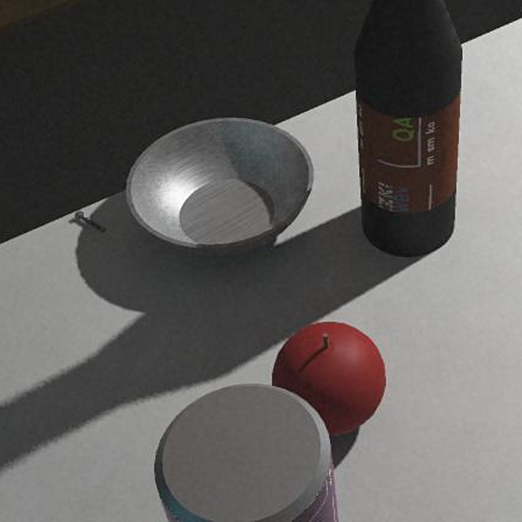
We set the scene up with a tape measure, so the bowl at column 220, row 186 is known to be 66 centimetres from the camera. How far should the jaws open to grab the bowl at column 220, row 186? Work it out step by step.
Distance from the camera ≈ 66.0 cm (from the question)
Edges: (126, 186), (311, 186)
Size in pixels = 311 - 126 = 185 px
Focal length ≈ 1060 px
Real size = distance from the camera · size in pixels / focal length = 66.0 · 185 / 1060 = 11.5 cm
